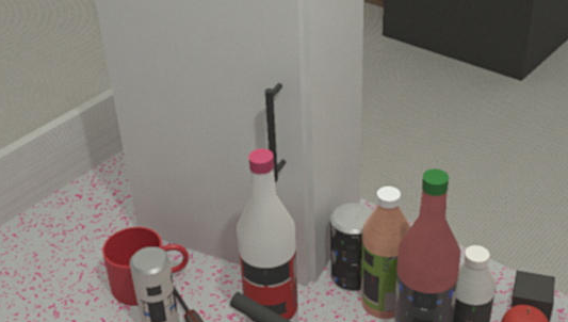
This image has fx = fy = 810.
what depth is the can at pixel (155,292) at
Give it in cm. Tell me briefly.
The can at pixel (155,292) sits about 109.9 centimeters away.
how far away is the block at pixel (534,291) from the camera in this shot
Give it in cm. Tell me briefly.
113.6 centimeters, roughly.
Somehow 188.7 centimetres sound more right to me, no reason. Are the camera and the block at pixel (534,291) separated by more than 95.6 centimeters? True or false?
True.
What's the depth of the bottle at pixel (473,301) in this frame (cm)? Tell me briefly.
106.2 centimeters.
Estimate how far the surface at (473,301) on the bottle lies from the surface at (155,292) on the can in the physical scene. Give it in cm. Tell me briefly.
I get 42 centimeters.
